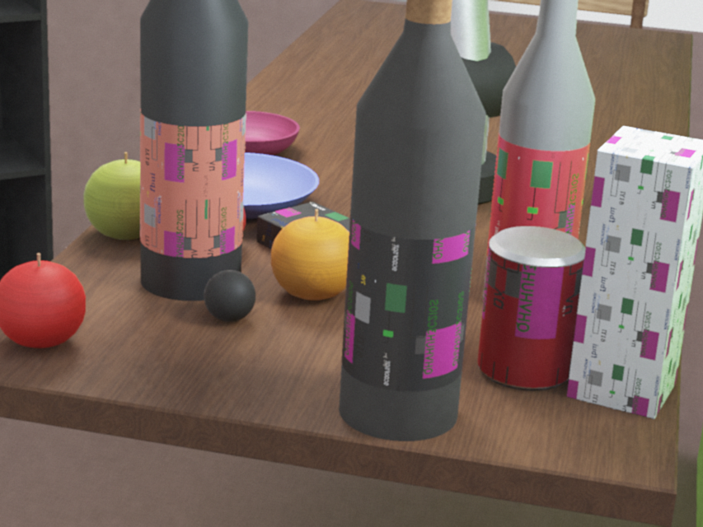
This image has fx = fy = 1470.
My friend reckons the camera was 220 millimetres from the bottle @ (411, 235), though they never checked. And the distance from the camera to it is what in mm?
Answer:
985 millimetres
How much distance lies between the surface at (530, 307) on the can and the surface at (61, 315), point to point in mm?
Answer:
356 millimetres
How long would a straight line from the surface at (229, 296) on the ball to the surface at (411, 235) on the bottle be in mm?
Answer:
250 millimetres
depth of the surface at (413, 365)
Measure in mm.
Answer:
1023 millimetres
